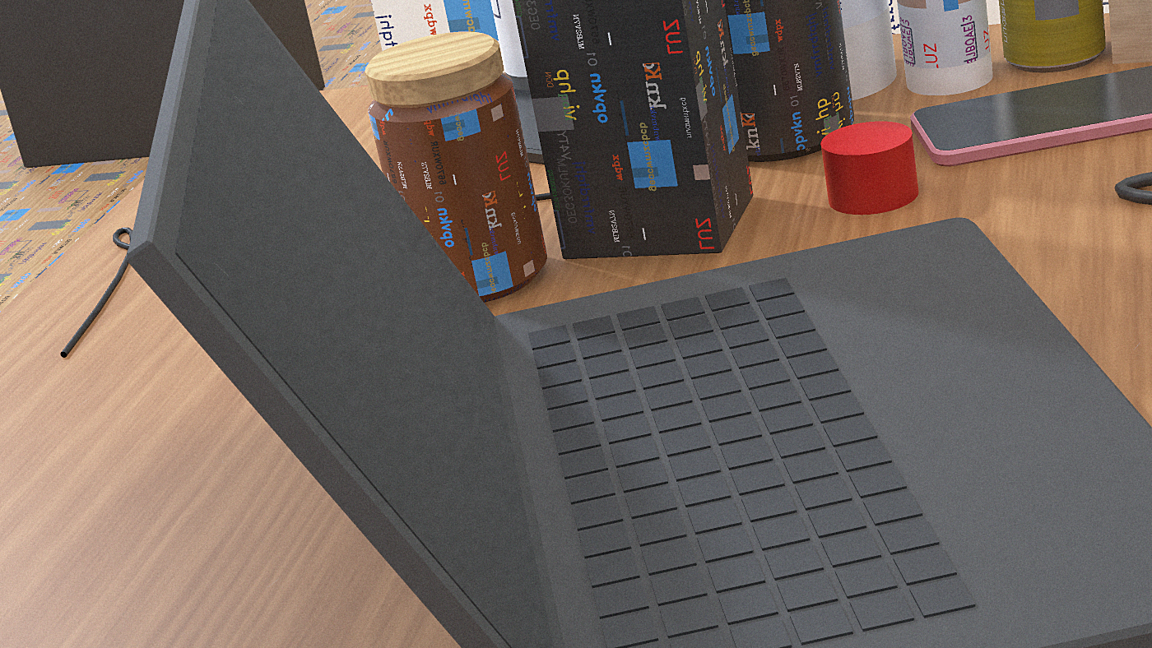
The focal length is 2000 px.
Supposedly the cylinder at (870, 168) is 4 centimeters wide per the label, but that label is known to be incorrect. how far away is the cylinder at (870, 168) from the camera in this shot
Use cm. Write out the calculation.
Actual size ≈ 4.1 cm
Endpoints: (824, 173), (914, 162)
Apparent size = √((914 − 824)² + (173 − 162)²) = 91 px
Distance = focal length × actual size / apparent size = 2000 × 4.1 / 91 = 90.1 cm
